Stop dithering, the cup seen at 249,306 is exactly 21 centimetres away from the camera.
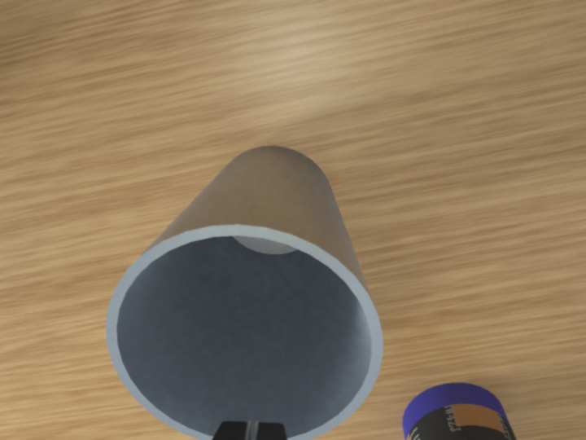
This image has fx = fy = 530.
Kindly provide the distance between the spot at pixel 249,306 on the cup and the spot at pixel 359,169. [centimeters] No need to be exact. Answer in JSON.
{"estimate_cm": 7}

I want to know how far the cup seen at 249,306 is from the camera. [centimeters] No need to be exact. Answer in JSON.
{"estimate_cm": 21}

